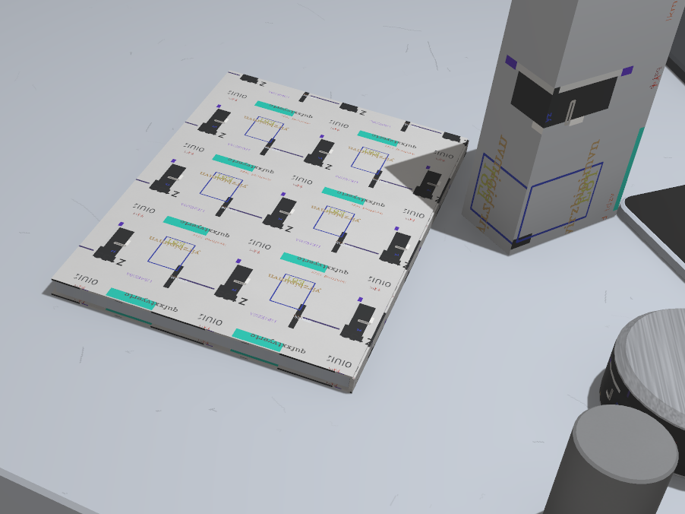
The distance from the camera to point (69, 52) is 30.3 inches.
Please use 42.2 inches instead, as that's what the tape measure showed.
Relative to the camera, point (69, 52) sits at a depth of 42.2 inches.
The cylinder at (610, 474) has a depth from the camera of 25.8 inches.
